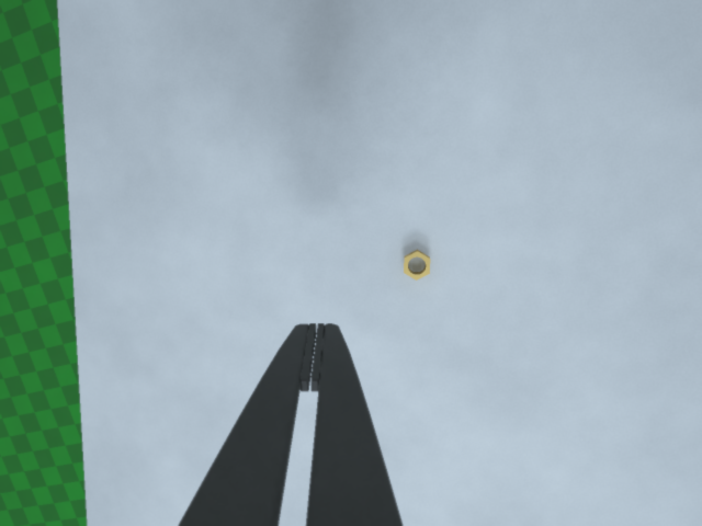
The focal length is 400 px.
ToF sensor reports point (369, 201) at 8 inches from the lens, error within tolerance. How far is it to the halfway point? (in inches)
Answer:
4 inches
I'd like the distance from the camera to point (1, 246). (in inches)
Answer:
9.5 inches
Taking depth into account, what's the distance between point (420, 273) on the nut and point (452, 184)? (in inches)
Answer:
1.8 inches
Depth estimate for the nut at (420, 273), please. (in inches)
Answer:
7.9 inches
